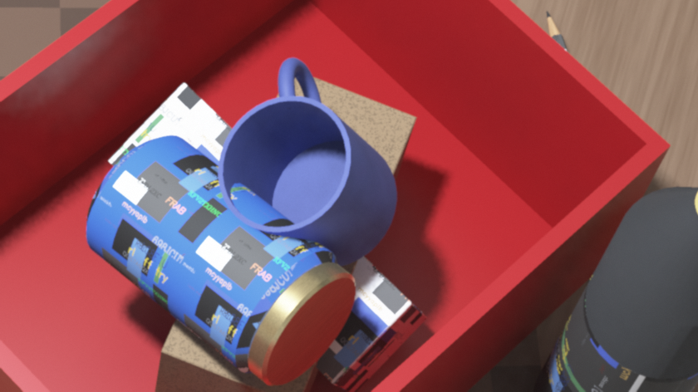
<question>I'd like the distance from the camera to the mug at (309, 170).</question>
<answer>1.39 meters</answer>
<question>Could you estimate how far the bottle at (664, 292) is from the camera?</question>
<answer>1.25 meters</answer>
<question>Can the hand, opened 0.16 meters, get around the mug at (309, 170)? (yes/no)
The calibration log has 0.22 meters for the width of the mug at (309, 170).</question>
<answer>No</answer>
